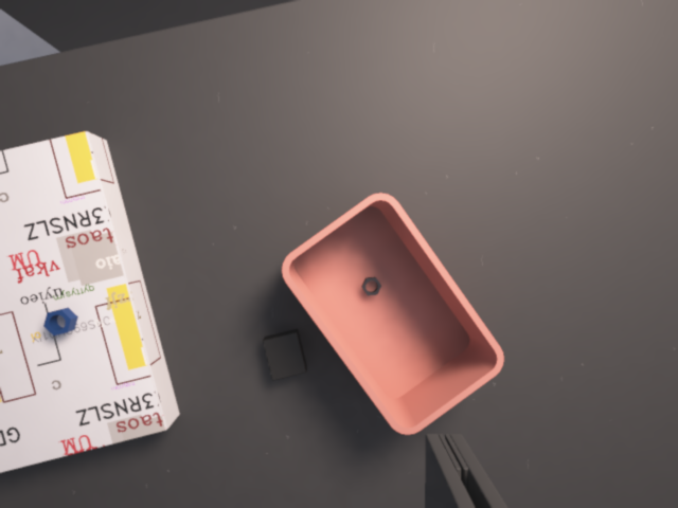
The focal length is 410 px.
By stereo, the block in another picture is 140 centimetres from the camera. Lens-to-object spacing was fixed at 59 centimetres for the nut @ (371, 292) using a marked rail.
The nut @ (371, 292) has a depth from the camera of 59 centimetres.
